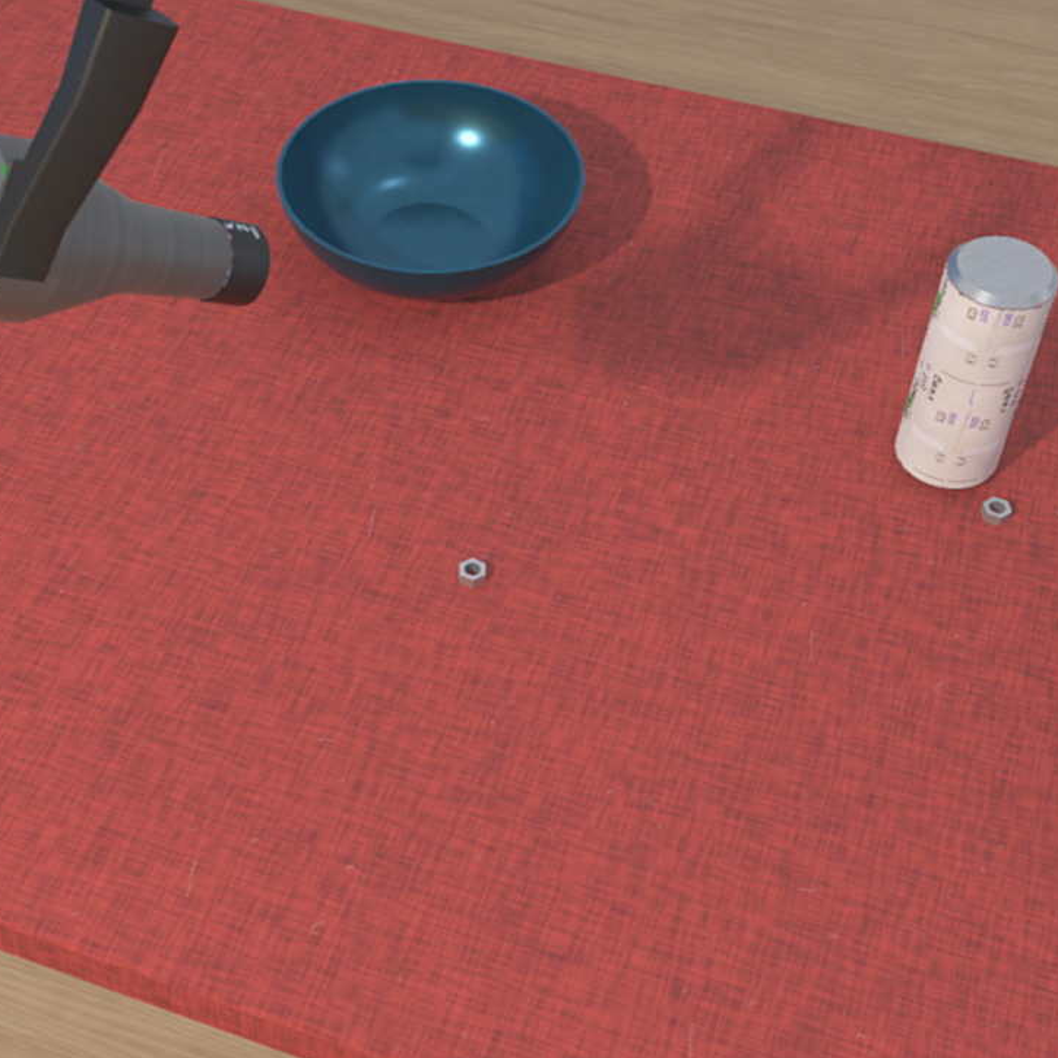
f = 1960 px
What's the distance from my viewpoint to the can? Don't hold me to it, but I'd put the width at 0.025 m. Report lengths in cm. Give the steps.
True span ≈ 5.1 cm
Edges: (923, 345), (1025, 379)
Apparent span = √((1025 - 923)² + (379 - 345)²) = 108 px
Depth = focal length × true span / apparent span = 1960 × 5.1 / 108 = 92.6 cm
